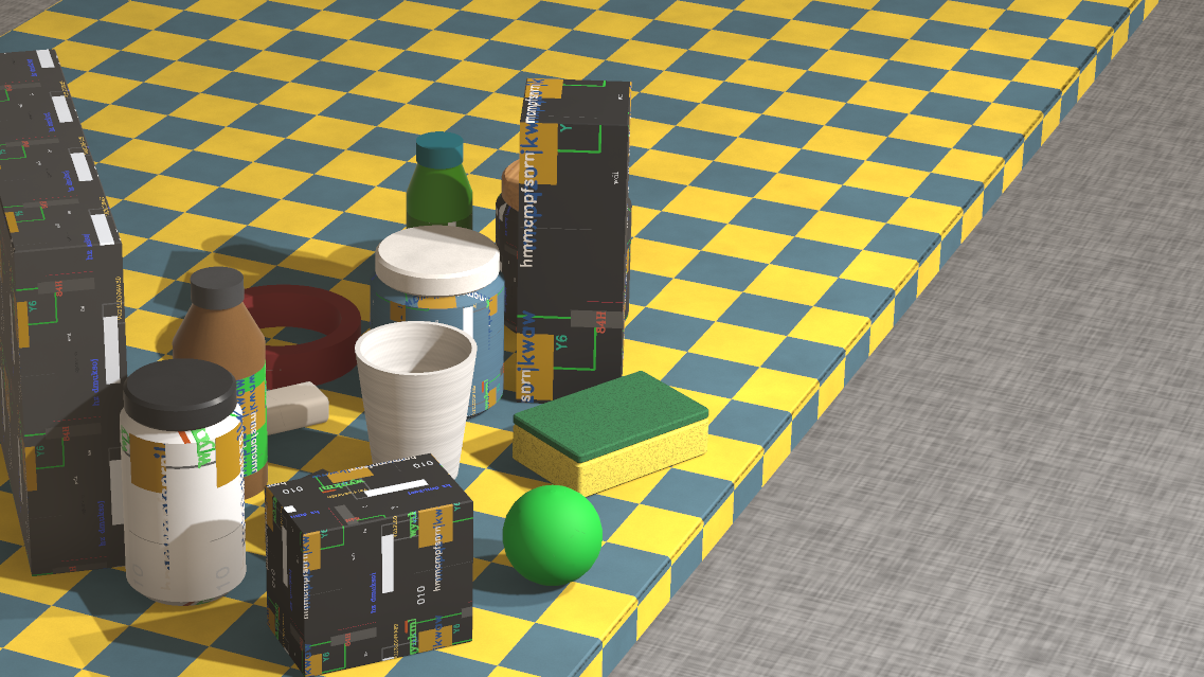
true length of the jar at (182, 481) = 0.4 feet
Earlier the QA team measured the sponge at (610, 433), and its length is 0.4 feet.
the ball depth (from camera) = 6.5 feet
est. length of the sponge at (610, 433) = 0.4 feet
